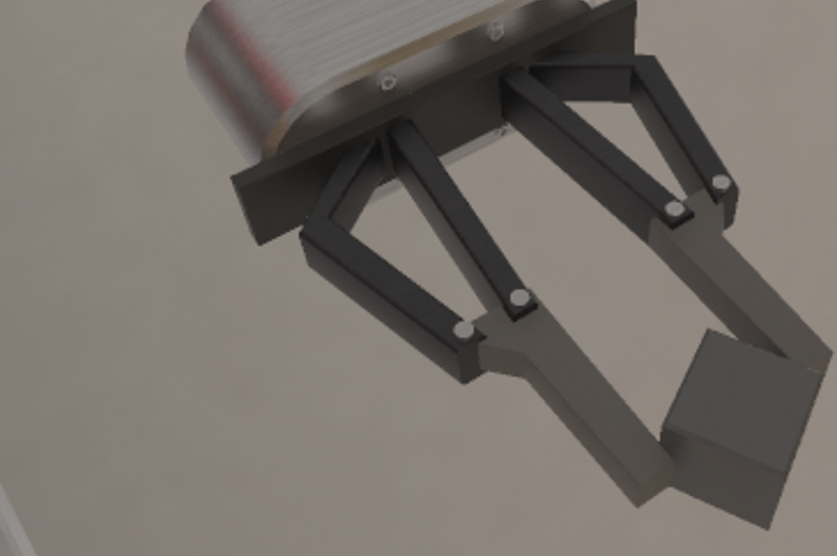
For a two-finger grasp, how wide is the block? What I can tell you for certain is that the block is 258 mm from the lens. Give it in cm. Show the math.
Depth ≈ 25.8 cm (from the question)
Opposite edges: (673, 403), (797, 452)
Size in the image = √((797 − 673)² + (452 − 403)²) = 133 px
Focal length ≈ 1030 px
Physical size = depth × size in the image / focal length = 25.8 × 133 / 1030 = 3.3 cm
